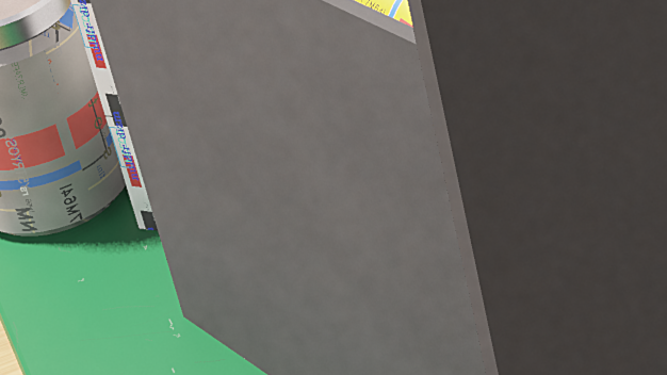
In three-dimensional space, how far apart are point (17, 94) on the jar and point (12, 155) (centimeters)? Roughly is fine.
3
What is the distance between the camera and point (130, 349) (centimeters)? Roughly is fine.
99
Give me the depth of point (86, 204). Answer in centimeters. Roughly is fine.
108
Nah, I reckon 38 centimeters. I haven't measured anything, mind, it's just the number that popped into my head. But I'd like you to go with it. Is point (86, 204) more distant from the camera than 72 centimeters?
Yep.
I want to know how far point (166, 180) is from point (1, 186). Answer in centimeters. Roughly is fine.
15
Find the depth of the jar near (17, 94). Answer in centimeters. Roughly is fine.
104
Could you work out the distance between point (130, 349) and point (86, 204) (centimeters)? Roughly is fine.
11
